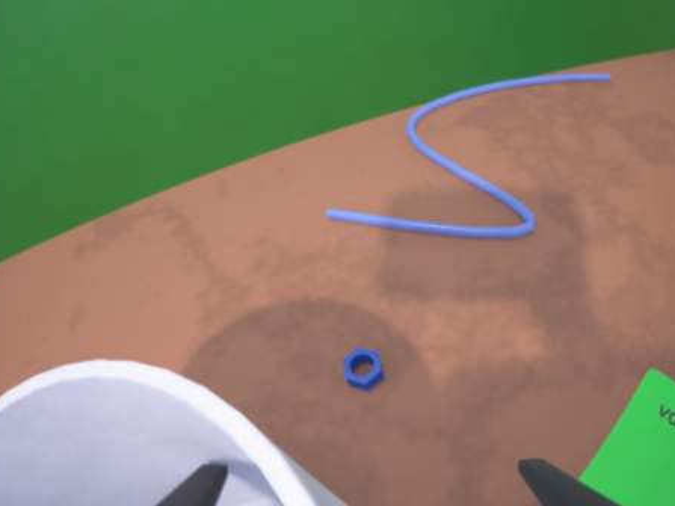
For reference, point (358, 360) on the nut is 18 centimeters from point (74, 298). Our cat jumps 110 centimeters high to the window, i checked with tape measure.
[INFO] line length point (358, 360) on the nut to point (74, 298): 18 centimeters
